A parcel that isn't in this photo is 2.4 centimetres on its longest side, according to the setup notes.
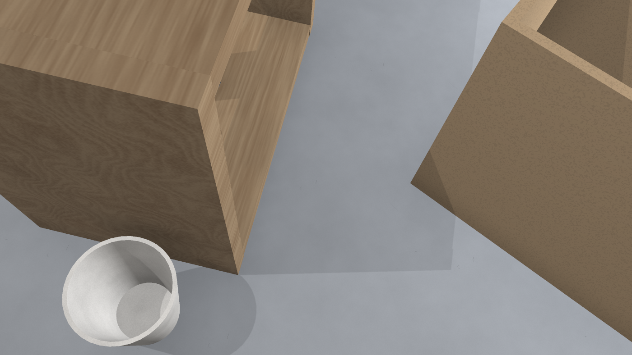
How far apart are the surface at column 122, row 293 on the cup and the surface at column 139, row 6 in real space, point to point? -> Roughly 26.9 centimetres.
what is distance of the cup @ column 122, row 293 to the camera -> Roughly 42.1 centimetres.
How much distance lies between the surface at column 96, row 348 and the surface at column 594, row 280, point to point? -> Roughly 40.1 centimetres.
